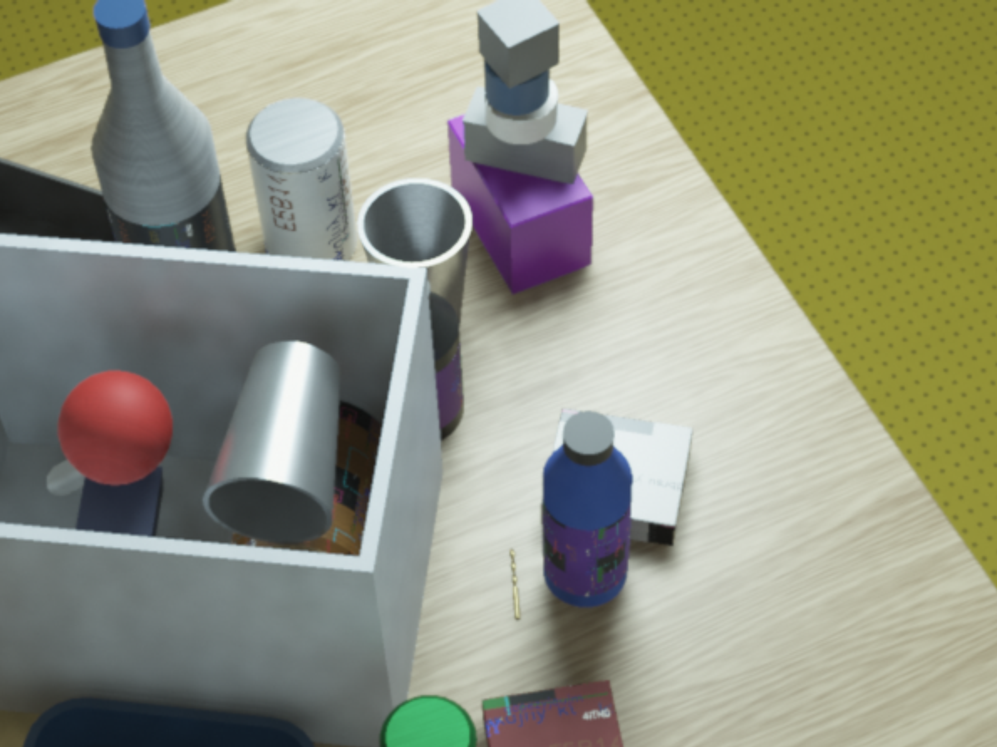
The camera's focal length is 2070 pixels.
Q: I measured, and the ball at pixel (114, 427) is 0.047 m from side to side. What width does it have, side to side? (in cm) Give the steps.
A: Actual span ≈ 4.7 cm (given)
So the width is 4.7 cm.
